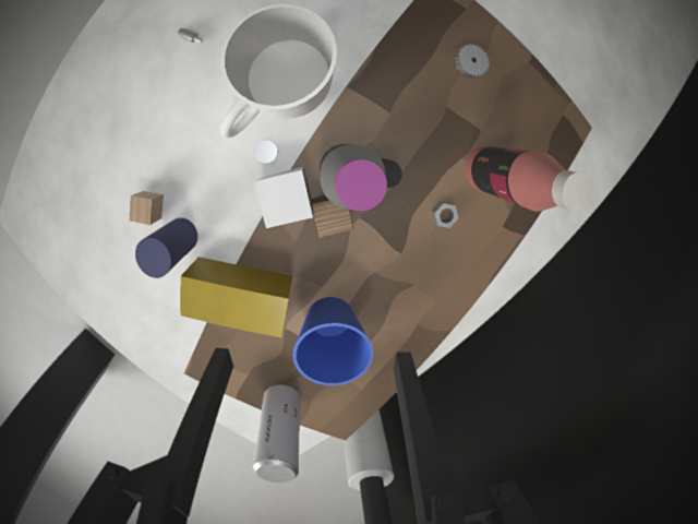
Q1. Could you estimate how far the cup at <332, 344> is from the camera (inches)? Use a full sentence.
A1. The camera sees the cup at <332, 344> at a depth of 14.6 inches.

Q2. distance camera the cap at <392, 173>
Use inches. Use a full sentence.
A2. The cap at <392, 173> has a depth from the camera of 11.6 inches.

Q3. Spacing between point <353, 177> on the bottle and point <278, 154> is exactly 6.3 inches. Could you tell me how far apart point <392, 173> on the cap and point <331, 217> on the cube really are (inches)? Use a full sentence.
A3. The direct distance between point <392, 173> on the cap and point <331, 217> on the cube works out to 2.9 inches.

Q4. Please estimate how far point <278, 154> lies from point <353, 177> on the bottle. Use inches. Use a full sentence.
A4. As the crow flies, point <353, 177> on the bottle to point <278, 154> is 6.3 inches.

